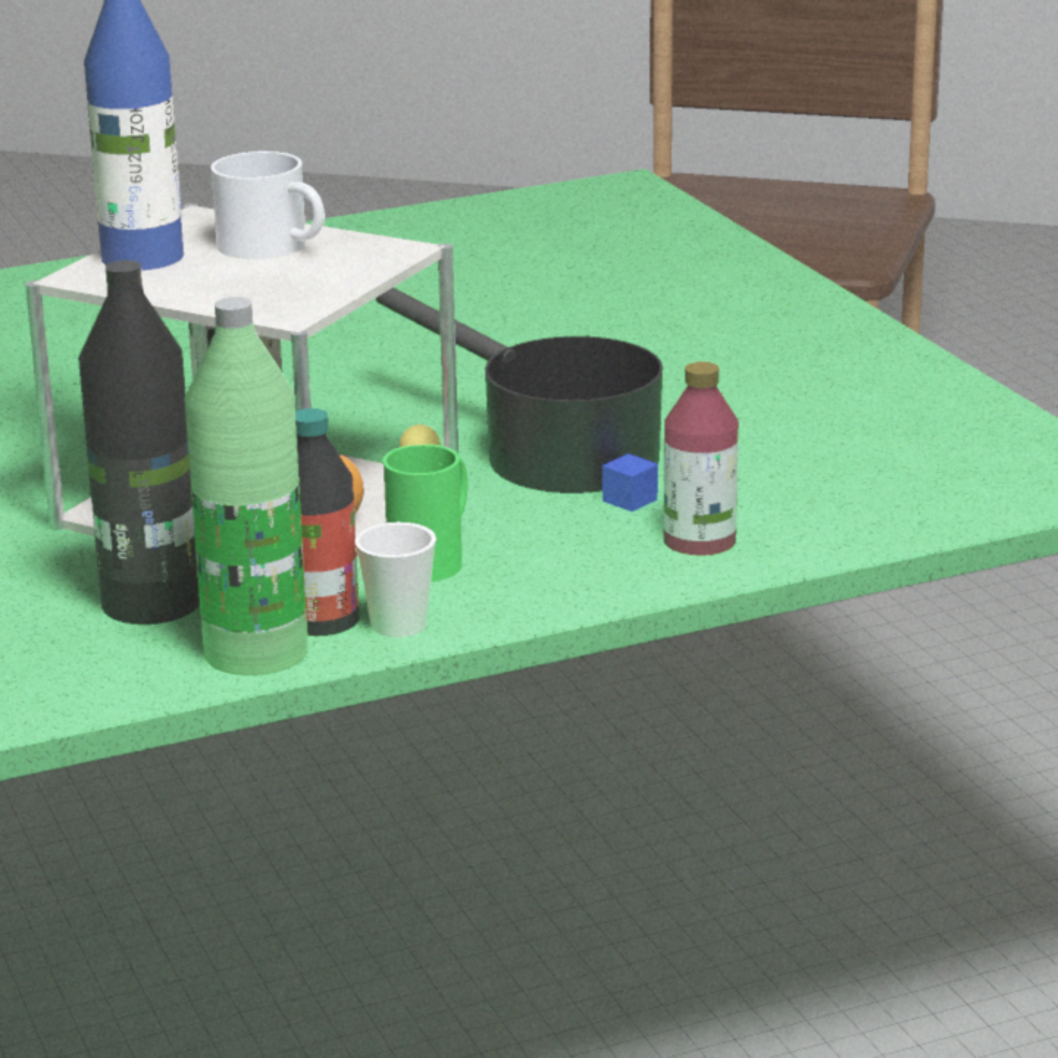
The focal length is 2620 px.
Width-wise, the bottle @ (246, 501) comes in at 0.09 m.
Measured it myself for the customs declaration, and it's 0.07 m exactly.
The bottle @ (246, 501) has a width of 0.07 m.
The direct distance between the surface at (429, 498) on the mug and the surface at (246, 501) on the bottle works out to 0.19 m.
